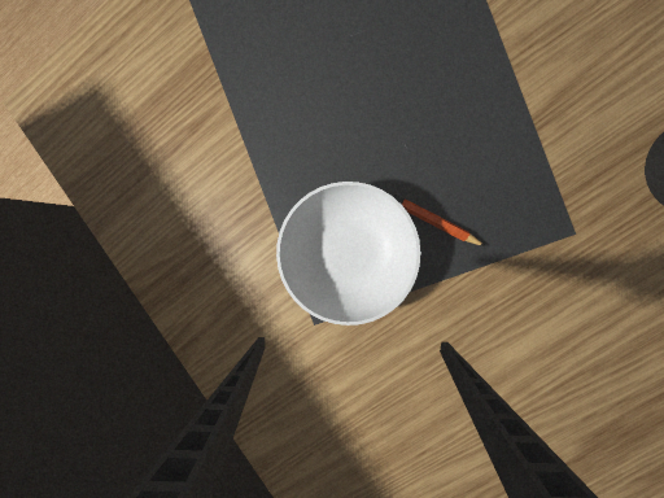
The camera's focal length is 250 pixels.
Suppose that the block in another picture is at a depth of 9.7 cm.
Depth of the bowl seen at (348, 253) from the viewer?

About 25.8 cm from the camera.

